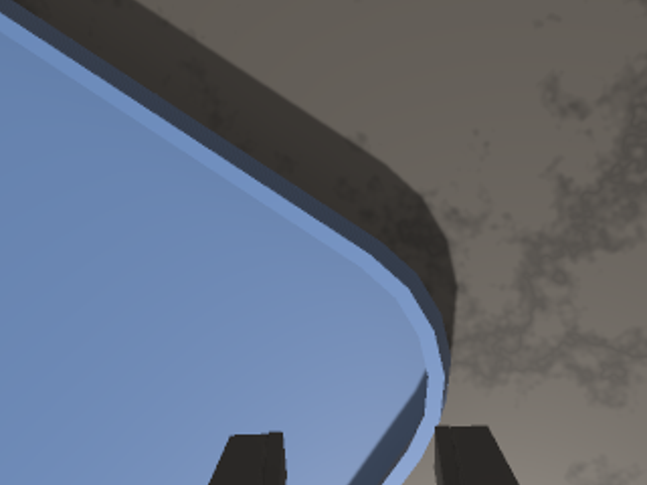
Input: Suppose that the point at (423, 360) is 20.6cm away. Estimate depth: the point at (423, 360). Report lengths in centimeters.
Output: Using the given value, 20.6 centimetres.
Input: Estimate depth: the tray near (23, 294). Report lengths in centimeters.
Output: 23.1 centimetres from the camera.
